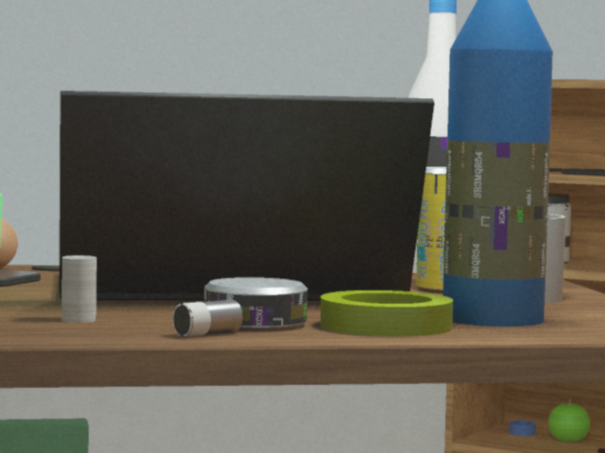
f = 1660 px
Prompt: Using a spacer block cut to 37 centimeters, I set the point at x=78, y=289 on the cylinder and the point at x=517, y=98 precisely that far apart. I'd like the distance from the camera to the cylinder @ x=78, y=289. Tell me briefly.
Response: The depth is 128 centimeters.

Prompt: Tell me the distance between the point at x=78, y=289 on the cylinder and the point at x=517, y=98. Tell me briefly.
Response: The answer is 37 centimeters.

